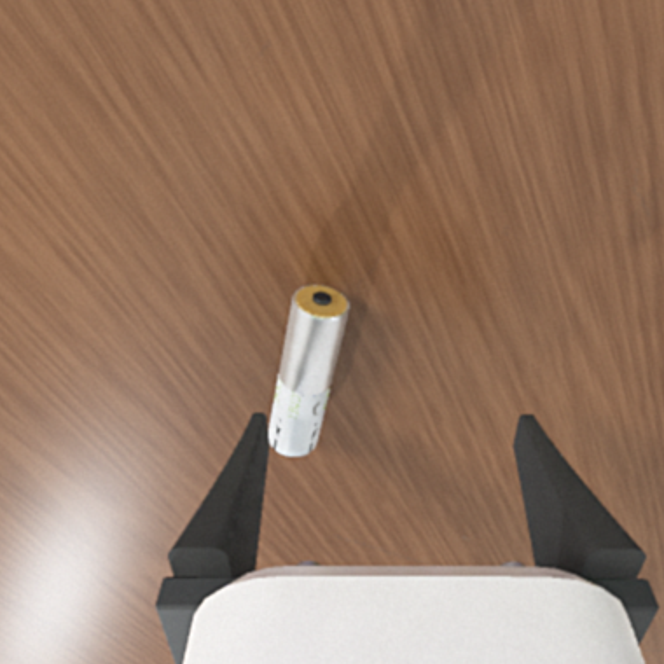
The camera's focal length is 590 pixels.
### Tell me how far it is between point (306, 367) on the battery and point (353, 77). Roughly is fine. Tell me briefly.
Roughly 7 centimeters in a straight line.

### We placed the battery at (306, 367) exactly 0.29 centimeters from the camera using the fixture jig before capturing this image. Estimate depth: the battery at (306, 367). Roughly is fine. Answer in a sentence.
About 15 centimeters, going by the photo. Is 0.29 centimeters a typo?

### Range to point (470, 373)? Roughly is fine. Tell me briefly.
17 centimeters from the camera.

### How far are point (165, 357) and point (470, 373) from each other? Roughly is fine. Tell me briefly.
roughly 9 centimeters

